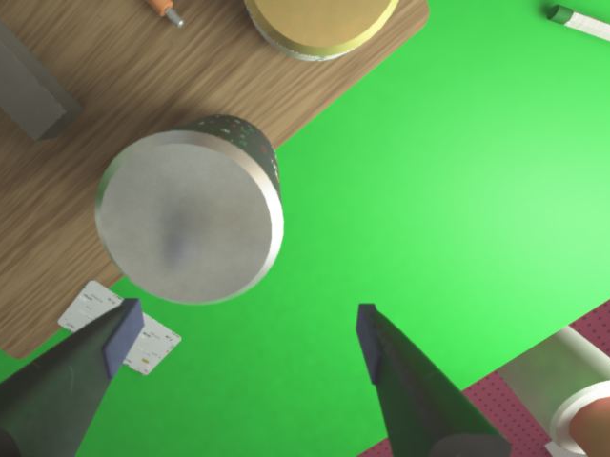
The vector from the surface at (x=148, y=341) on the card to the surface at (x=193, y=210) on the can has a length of 201 mm.
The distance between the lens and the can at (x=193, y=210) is 126 mm.
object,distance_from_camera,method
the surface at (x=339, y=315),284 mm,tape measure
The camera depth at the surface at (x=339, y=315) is 284 mm.
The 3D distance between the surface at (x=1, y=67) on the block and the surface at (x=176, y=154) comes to 150 mm.
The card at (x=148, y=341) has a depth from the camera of 276 mm.
